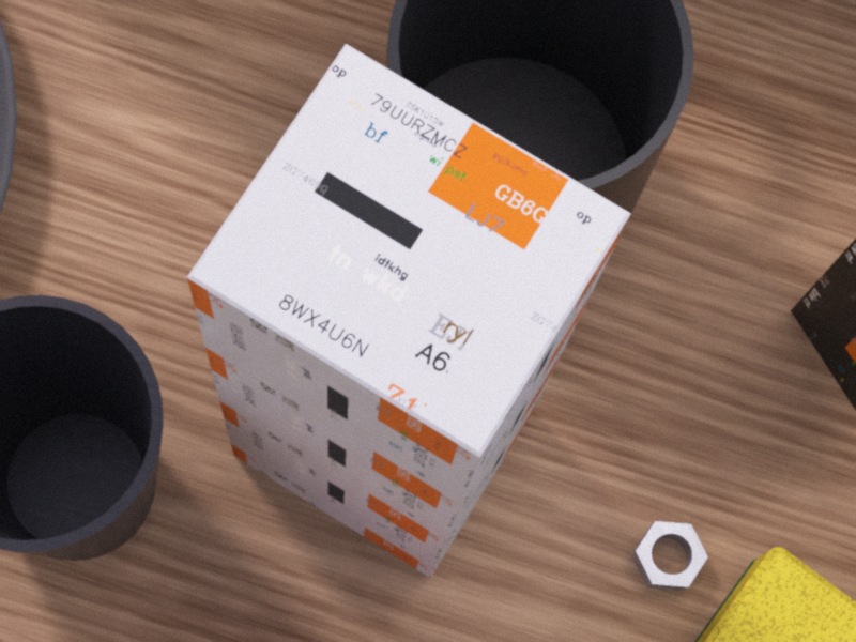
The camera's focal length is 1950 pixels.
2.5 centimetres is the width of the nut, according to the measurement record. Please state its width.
2.5 centimetres

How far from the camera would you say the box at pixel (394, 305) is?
53.4 centimetres

